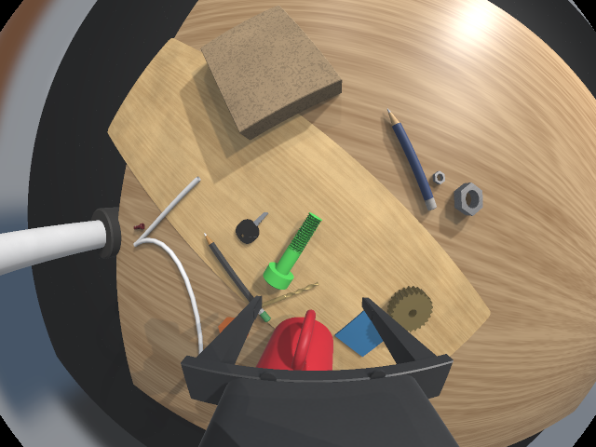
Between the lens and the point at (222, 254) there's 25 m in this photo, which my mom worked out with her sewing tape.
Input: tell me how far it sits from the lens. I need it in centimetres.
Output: Roughly 25 centimeters. The 25 m figure must have the wrong number or unit.
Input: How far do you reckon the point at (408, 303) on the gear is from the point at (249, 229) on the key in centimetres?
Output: 19.4 centimeters
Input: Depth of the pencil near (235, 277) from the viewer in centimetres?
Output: 24.7 centimeters
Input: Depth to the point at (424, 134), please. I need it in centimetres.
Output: 20.6 centimeters
